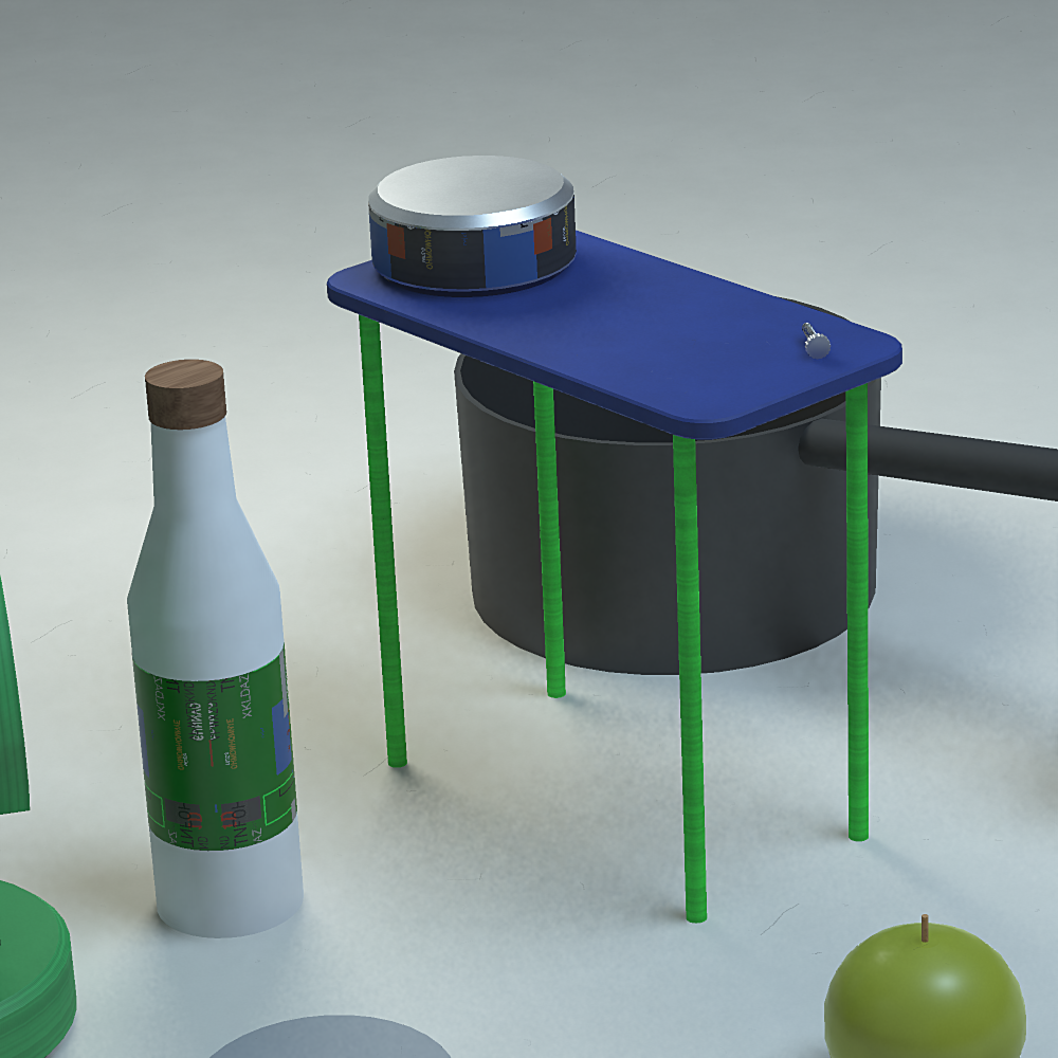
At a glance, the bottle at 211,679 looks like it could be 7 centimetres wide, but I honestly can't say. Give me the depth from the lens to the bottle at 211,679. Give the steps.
Actual span ≈ 5.9 cm
Edge pixels: (132, 655), (283, 641)
Apparent span = √((283 − 132)² + (655 − 641)²) = 152 px
Focal length ≈ 3540 px
Depth = focal length × actual span ÷ apparent span = 3540 × 5.9 ÷ 152 = 137.4 cm
